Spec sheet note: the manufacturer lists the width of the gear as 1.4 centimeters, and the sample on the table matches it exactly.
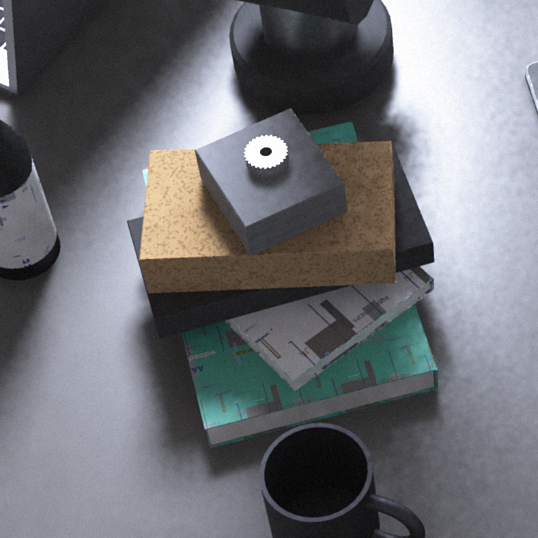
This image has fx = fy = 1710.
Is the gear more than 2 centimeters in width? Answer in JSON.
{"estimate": false}

